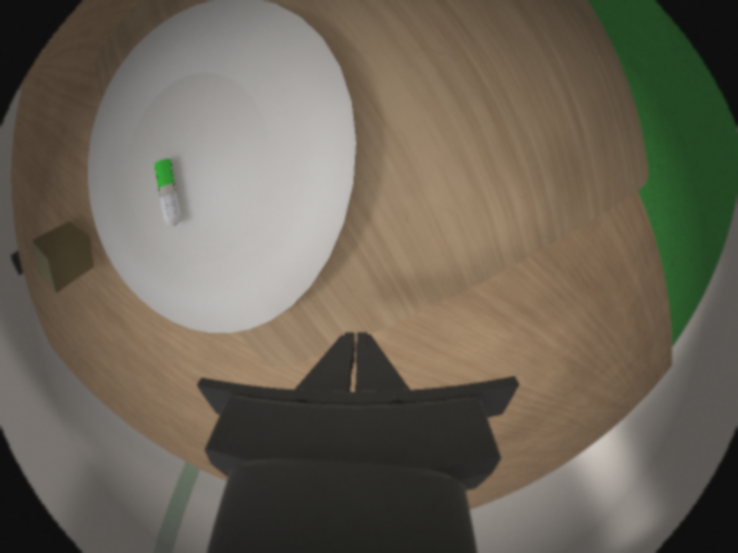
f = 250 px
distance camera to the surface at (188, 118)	0.116 meters
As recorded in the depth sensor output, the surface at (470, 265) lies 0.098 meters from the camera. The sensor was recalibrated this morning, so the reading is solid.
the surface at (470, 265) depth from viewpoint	0.098 meters
